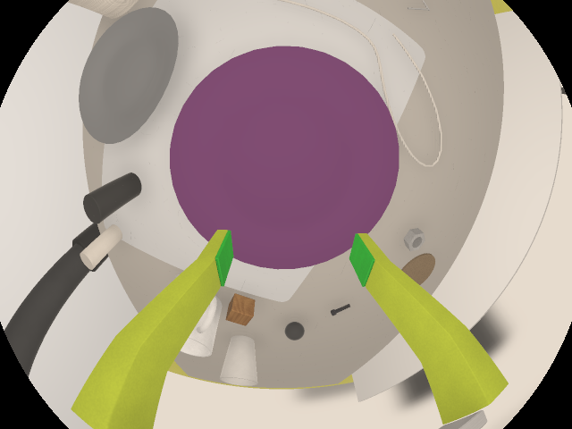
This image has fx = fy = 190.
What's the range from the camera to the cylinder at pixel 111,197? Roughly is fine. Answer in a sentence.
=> The cylinder at pixel 111,197 sits about 15cm away.
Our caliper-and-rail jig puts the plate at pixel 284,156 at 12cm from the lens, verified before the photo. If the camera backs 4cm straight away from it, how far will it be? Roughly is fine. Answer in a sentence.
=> That comes to 16cm.
